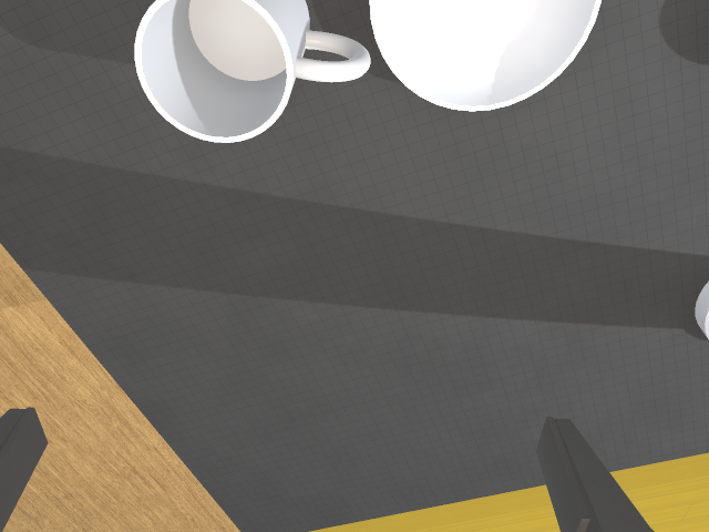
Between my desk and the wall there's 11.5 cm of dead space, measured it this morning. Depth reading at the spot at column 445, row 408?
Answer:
54.2 cm
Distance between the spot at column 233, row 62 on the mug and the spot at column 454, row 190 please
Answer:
16.8 cm
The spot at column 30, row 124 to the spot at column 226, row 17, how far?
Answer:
15.5 cm
